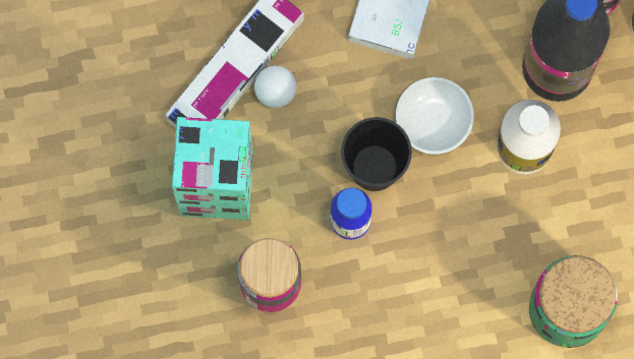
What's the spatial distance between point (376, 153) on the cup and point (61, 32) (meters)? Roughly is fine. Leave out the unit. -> 0.4
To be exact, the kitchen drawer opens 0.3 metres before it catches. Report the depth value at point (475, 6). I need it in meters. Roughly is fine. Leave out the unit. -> 3.2
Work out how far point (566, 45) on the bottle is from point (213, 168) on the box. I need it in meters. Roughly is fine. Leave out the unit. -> 0.4
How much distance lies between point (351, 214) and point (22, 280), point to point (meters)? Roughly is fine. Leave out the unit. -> 0.4
